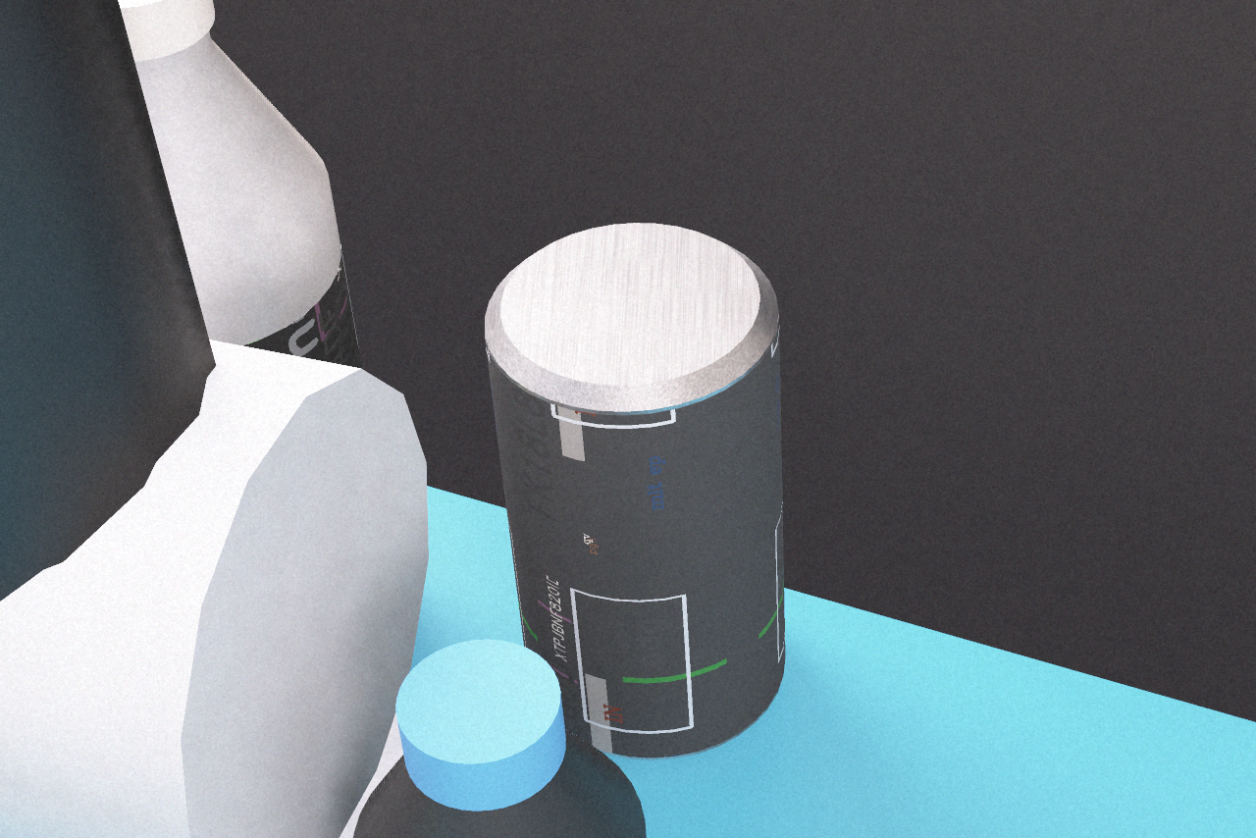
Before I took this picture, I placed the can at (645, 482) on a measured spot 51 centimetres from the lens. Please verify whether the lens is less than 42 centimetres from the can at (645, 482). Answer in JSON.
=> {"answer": false}
